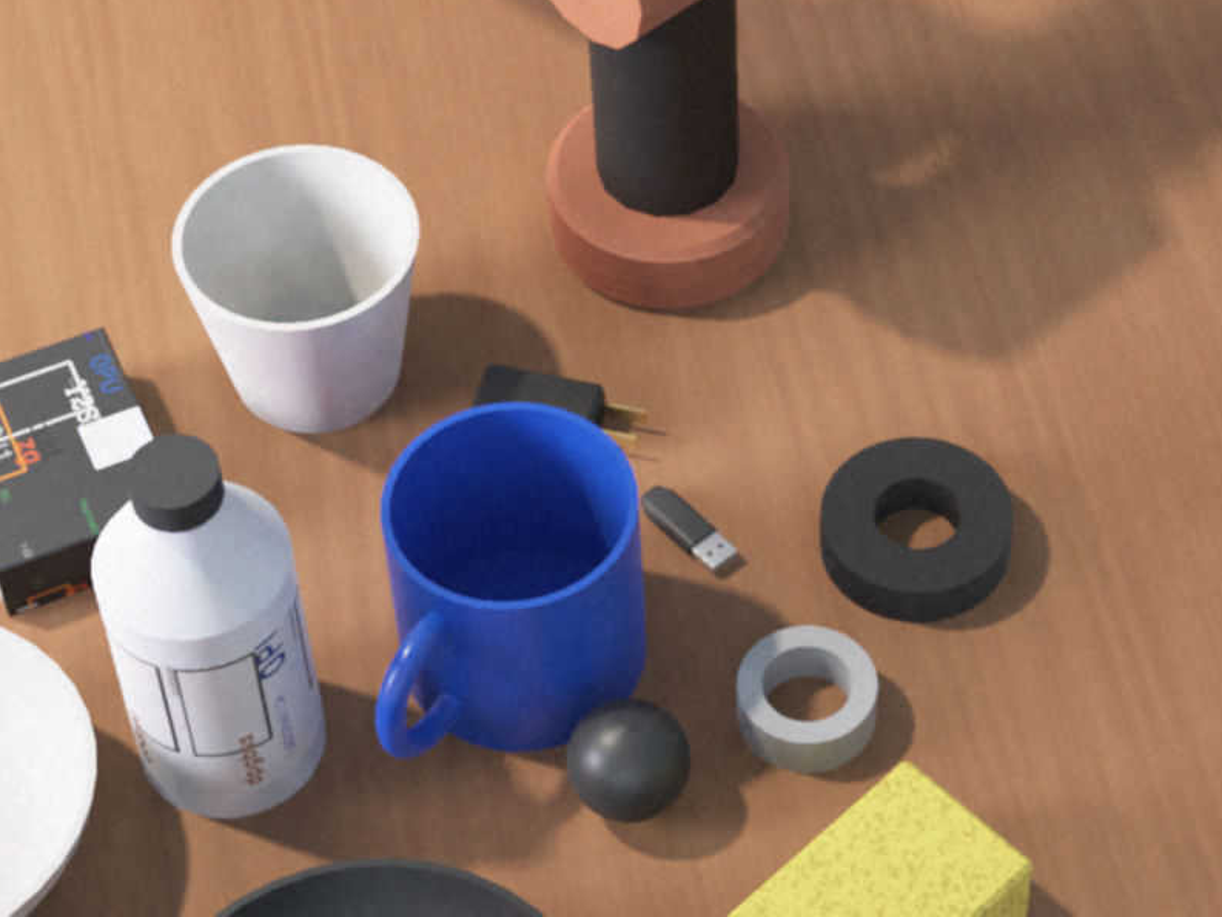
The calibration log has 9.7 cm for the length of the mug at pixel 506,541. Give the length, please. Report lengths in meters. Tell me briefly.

Based on your figure, 0.097 meters.

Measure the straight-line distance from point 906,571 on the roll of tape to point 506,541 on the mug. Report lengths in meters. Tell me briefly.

0.117 meters

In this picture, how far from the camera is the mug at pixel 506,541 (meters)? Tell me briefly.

That's 1.01 meters.

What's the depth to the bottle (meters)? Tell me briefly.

Depth: 0.893 meters.

